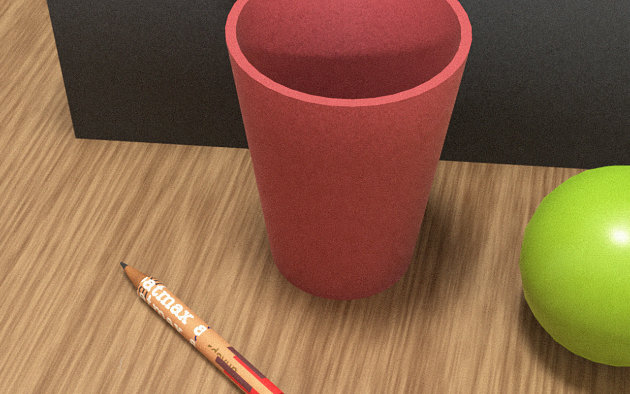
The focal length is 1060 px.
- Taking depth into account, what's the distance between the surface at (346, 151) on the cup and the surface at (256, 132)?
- 3 cm
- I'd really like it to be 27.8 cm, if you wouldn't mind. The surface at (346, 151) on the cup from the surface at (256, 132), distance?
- 3 cm
